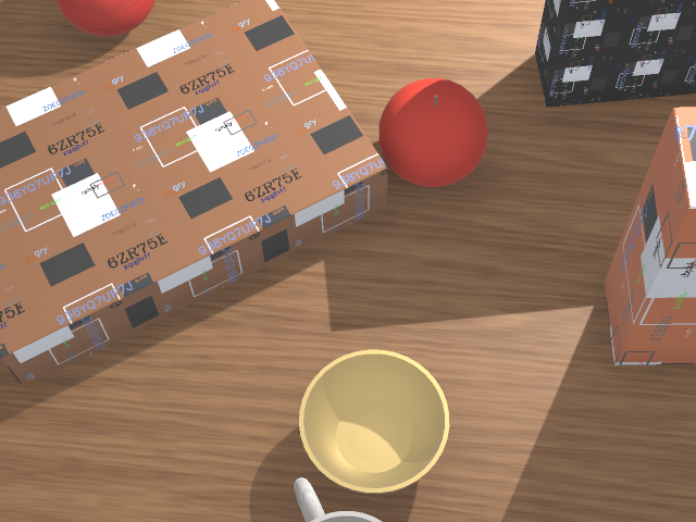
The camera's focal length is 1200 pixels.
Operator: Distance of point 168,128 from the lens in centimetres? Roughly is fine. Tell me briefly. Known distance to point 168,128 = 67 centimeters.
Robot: It's 67 centimeters away.
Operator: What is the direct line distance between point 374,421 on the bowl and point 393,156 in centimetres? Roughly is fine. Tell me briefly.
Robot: It comes to 15 centimeters.
